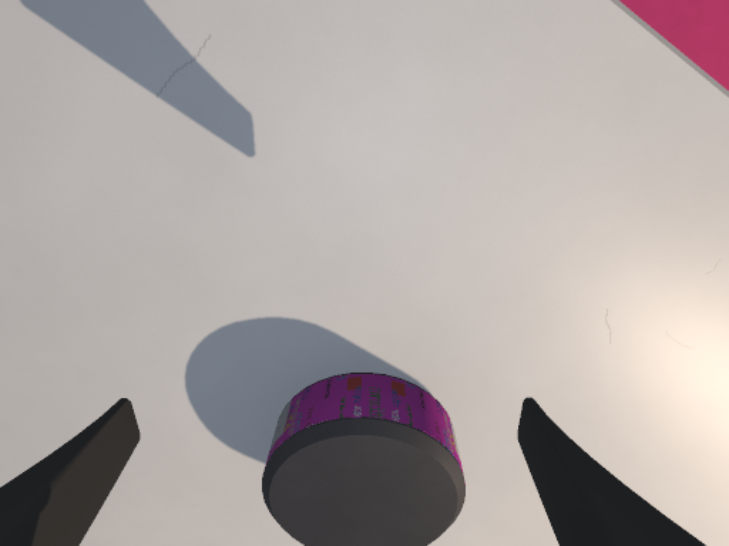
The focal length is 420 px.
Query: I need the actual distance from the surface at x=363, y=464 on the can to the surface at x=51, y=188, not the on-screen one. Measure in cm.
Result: Around 15.5 centimeters
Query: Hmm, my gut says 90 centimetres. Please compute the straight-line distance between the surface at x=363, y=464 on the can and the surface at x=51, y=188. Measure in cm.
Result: Around 15.5 centimeters
